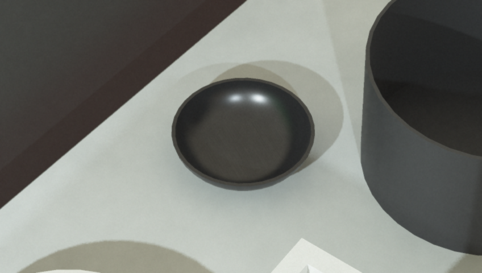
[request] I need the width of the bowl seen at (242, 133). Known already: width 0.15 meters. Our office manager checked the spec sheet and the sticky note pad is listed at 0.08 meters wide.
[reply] 0.15 meters
